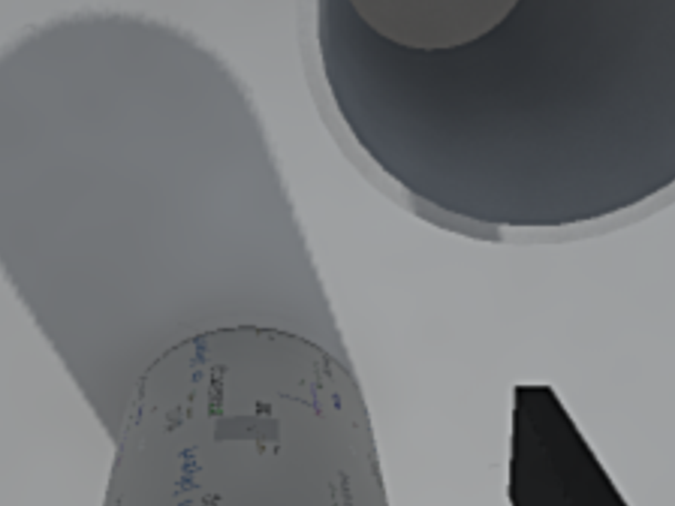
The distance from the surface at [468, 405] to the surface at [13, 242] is 13 centimetres.
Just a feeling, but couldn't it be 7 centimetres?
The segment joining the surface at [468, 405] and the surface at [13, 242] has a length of 13 centimetres.
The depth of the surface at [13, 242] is 25 centimetres.
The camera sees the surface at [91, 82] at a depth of 24 centimetres.
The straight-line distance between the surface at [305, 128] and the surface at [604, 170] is 9 centimetres.
